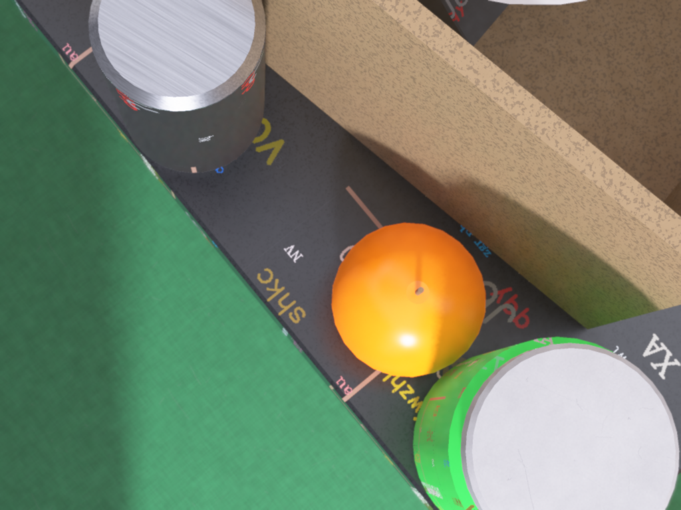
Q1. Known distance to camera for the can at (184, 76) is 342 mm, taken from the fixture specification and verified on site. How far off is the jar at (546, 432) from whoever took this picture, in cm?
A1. That's 33.1 cm.

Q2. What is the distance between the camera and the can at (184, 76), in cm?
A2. 34.2 cm.

